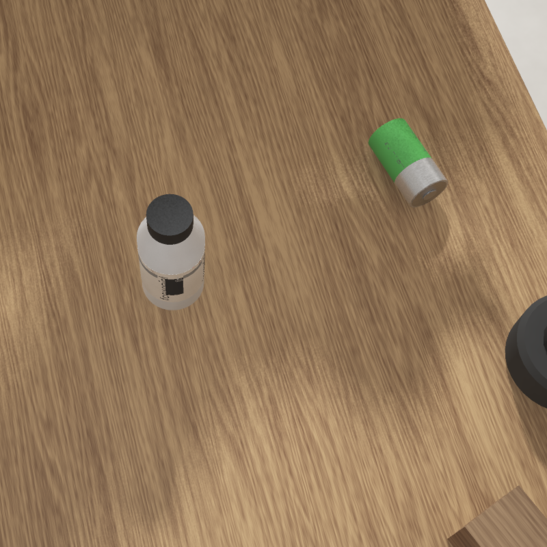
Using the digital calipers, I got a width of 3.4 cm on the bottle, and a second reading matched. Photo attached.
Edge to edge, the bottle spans 3.4 cm.
